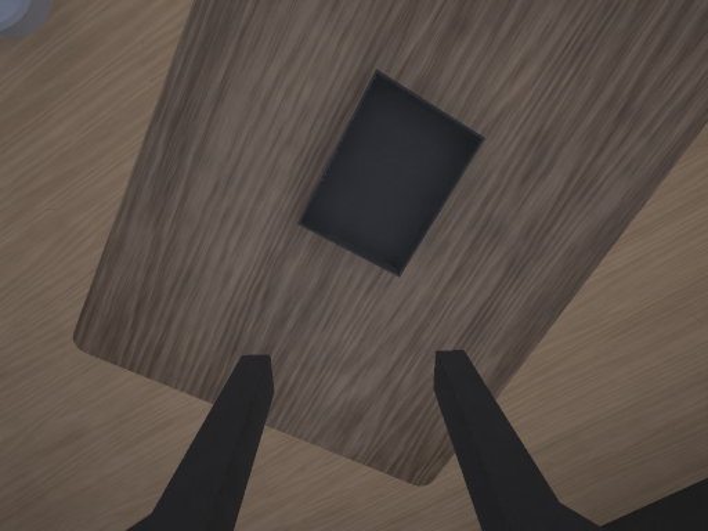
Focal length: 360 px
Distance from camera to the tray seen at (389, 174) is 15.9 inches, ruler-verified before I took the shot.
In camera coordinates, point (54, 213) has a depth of 16 inches.
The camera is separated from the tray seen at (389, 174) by 15.9 inches.
